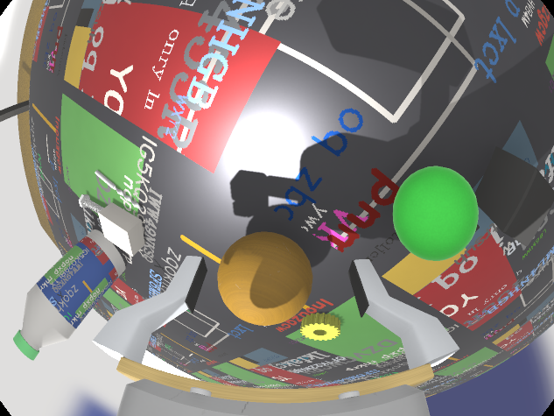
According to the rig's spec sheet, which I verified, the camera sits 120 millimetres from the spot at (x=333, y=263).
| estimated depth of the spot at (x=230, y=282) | 83 millimetres |
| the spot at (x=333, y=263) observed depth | 120 millimetres |
